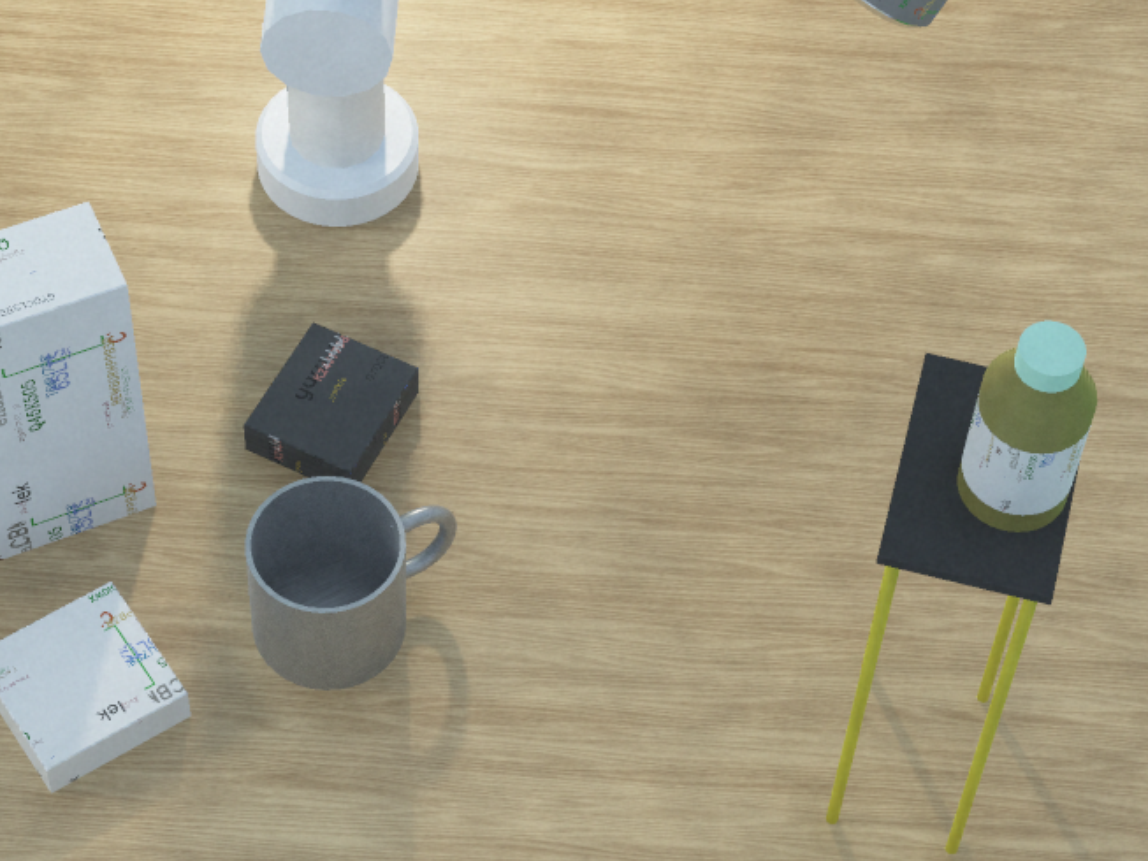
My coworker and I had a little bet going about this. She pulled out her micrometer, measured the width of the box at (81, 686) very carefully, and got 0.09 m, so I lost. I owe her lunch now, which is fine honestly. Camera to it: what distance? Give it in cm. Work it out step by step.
Real size = 9.0 cm (given)
Edge pixels: (9, 725), (154, 645)
Apparent size = √((154 − 9)² + (725 − 645)²) = 166 px
Focal length ≈ 3090 px
Distance from the camera = focal length × real size ÷ apparent size = 3090 × 9.0 ÷ 166 = 167.5 cm
